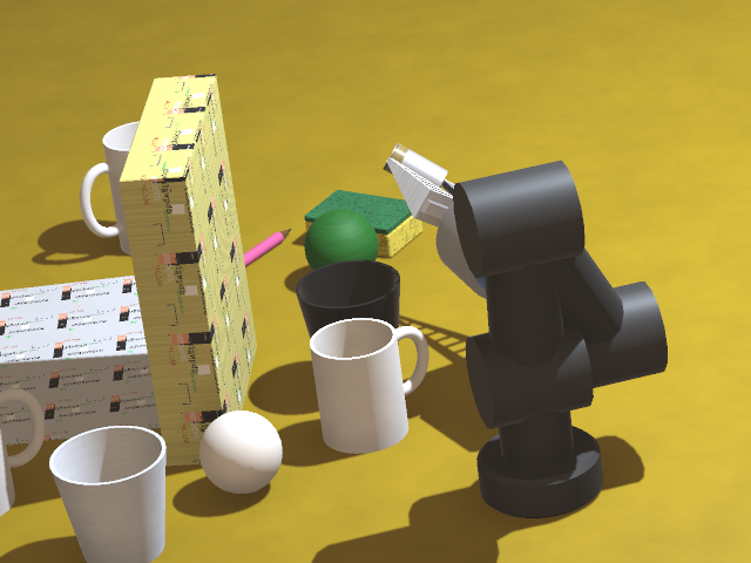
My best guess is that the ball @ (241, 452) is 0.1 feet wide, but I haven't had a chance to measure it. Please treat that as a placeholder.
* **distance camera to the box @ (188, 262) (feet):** 8.5
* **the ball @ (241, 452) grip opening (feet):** 0.2
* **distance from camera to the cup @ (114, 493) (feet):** 8.2
